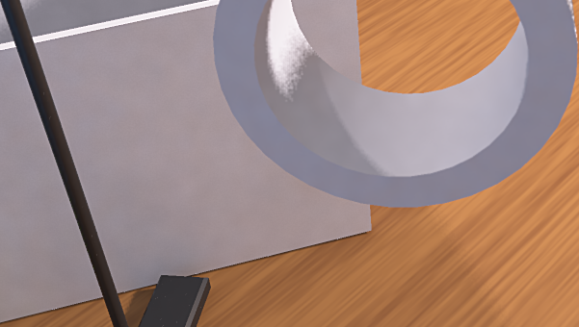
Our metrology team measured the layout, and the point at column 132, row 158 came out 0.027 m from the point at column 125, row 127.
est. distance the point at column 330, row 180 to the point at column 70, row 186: 0.184 m
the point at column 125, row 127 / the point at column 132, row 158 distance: 0.027 m
